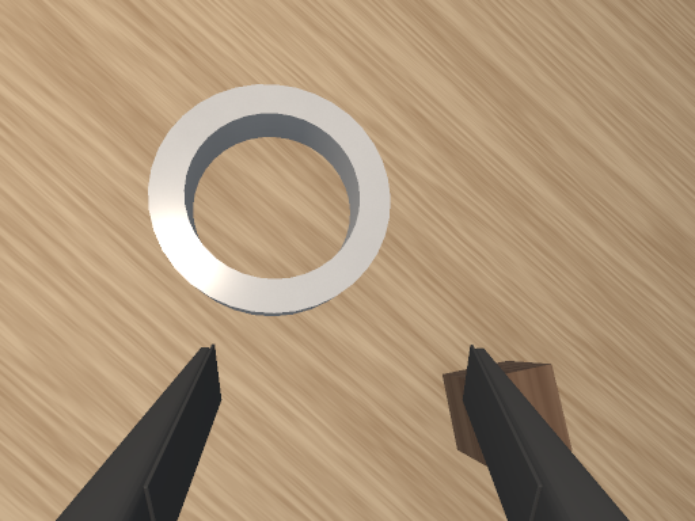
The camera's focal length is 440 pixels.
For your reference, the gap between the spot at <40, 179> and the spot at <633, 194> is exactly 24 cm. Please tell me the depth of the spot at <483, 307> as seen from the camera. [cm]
approximately 17.5 cm
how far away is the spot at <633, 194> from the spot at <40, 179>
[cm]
24 cm
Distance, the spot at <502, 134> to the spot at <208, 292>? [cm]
approximately 13.9 cm
